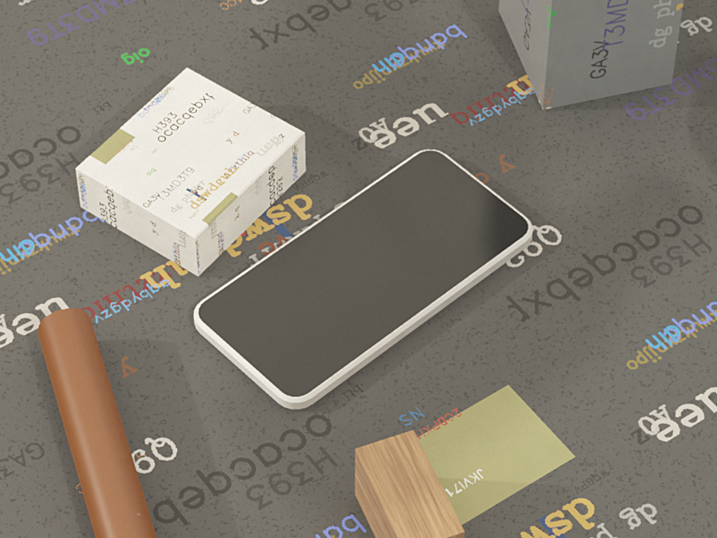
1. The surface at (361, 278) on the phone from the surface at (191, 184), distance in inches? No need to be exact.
4 in
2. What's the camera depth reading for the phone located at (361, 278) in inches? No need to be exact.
45 in or so.
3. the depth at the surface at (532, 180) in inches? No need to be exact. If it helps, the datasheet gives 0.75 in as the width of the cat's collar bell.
Approximately 47 in.
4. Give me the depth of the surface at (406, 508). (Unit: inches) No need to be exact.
Roughly 40 in.
